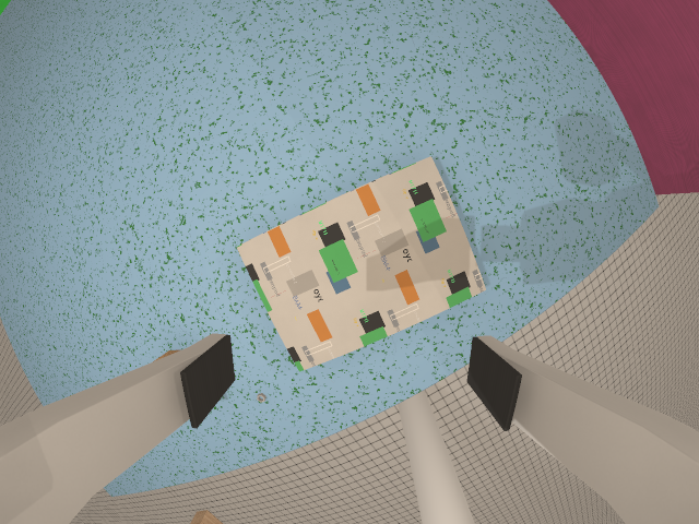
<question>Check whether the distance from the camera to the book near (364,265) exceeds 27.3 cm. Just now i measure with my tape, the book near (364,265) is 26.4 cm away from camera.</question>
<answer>no</answer>
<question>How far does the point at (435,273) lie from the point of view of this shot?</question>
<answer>26.3 cm</answer>
